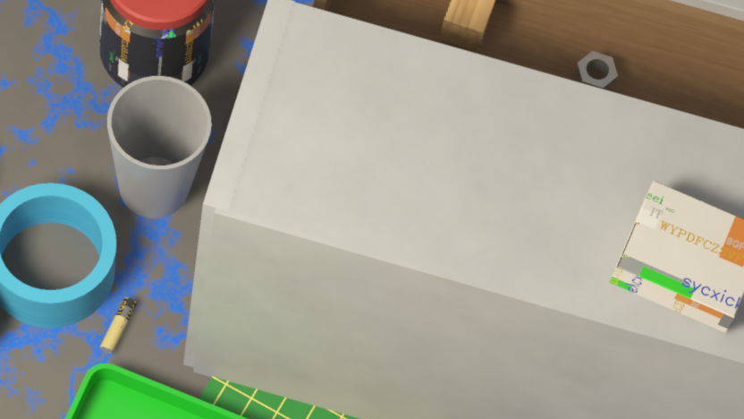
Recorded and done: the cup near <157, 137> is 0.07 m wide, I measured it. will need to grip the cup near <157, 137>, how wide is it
0.07 m
